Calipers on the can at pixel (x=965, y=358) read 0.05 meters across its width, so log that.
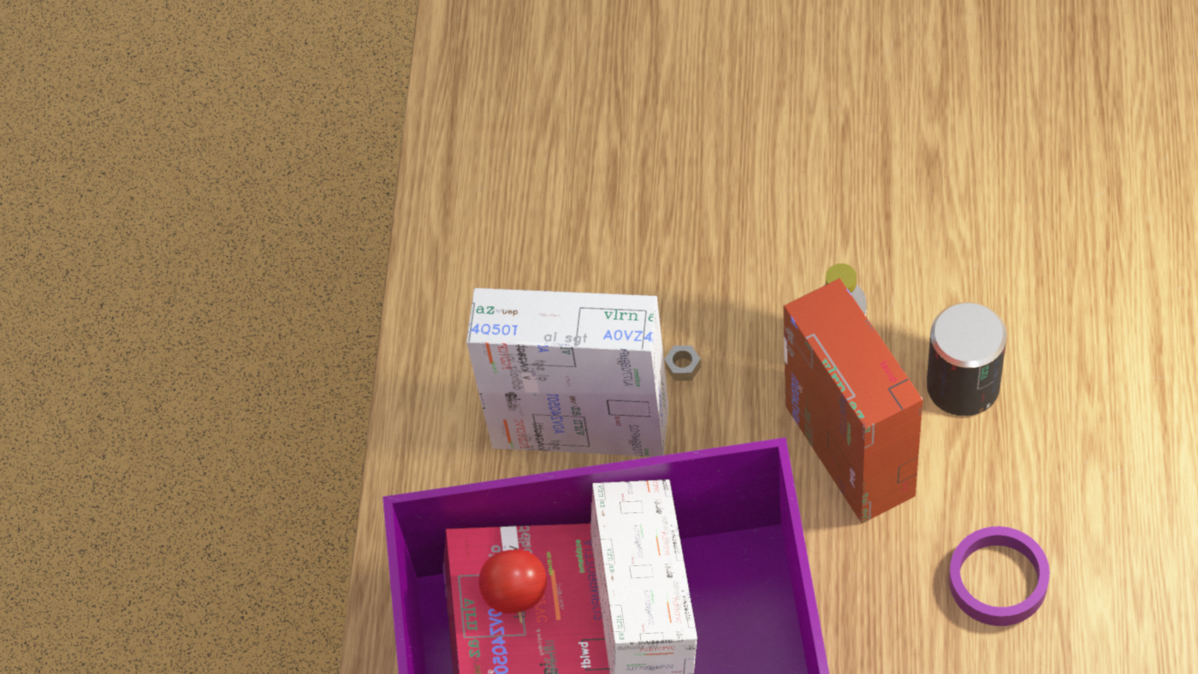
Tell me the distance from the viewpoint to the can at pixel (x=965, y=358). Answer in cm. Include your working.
Actual span = 5.0 cm (as stated)
Endpoints: (929, 355), (1003, 362)
Apparent span = sqrt((1003 - 929)**2 + (362 - 355)**2) = 74 px
Focal length ~ 2480 px
Depth = focal length * actual span / apparent span = 2480 * 5.0 / 74 = 167.6 cm
